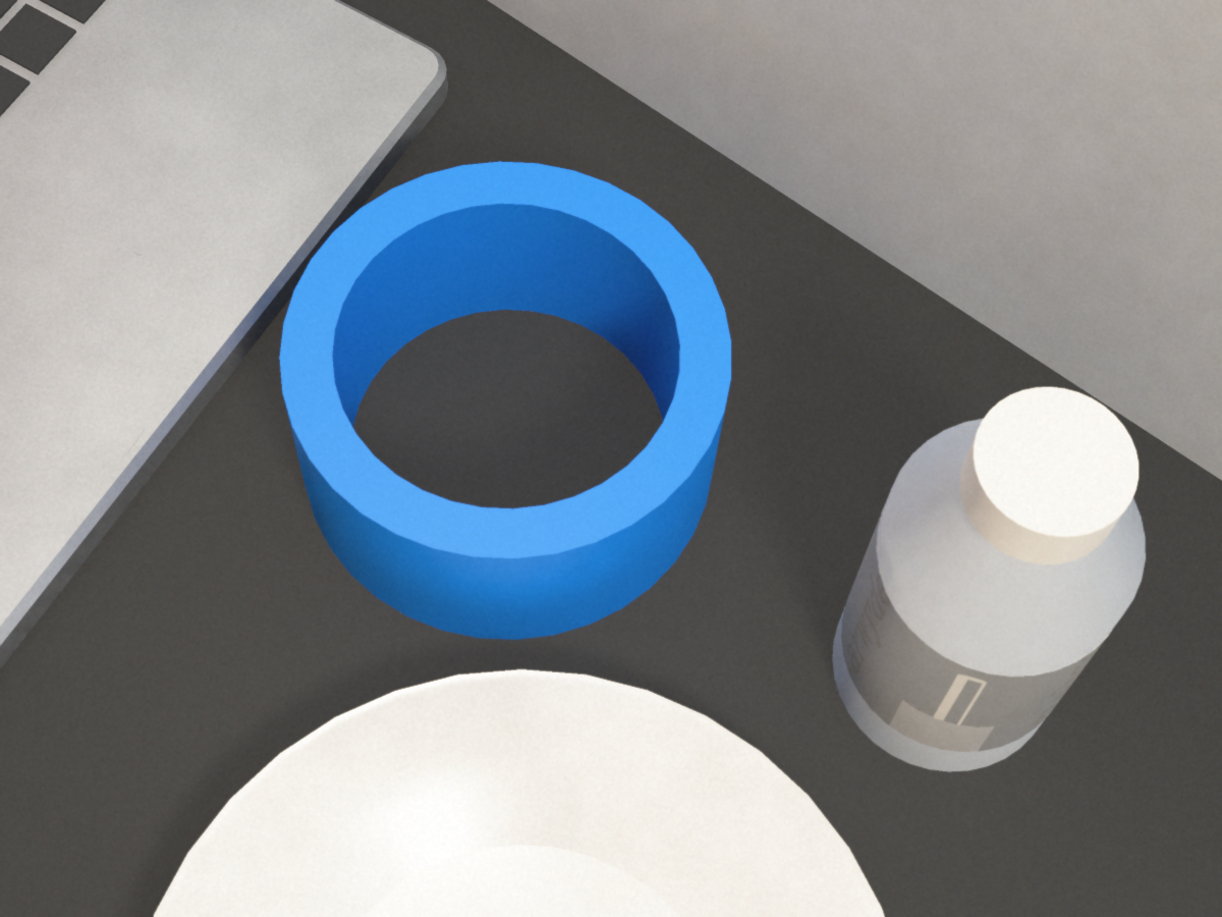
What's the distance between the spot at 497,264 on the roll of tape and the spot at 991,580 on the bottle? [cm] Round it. 16 cm
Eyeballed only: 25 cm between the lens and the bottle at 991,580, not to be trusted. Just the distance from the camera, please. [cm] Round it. 37 cm
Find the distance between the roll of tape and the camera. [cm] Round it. 47 cm
